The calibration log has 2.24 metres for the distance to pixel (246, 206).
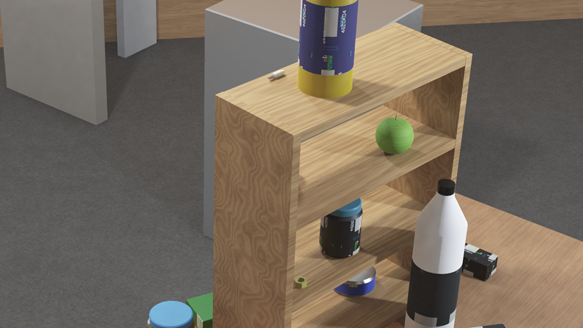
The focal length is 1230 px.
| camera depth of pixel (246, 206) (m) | 2.24 |
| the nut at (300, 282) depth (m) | 2.32 |
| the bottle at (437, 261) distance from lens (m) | 2.41 |
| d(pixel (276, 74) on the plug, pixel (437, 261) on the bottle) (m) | 0.5 |
